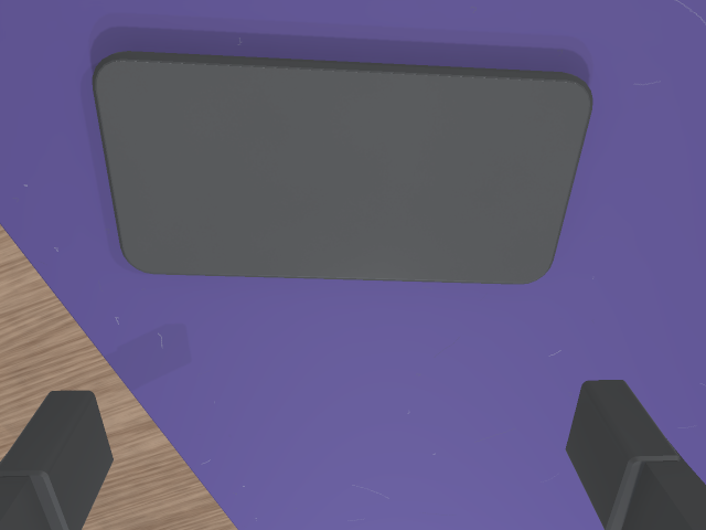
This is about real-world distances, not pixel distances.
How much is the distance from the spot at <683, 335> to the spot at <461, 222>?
11.6 cm.
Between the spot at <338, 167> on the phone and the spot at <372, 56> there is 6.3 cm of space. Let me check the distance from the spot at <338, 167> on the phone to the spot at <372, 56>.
6.3 cm.
